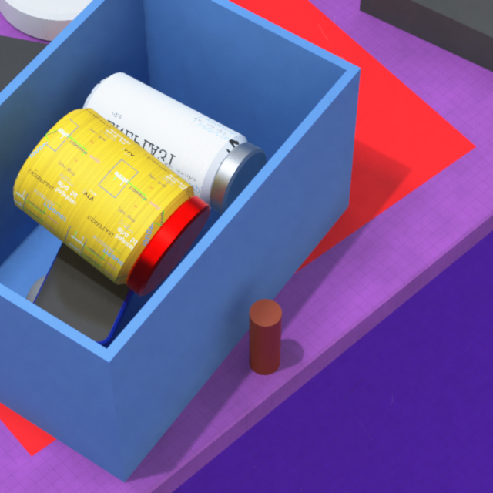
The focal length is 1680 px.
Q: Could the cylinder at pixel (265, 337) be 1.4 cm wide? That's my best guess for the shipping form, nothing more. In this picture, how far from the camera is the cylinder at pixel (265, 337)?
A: 122 cm.
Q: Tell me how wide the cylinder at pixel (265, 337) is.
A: 2.3 cm.
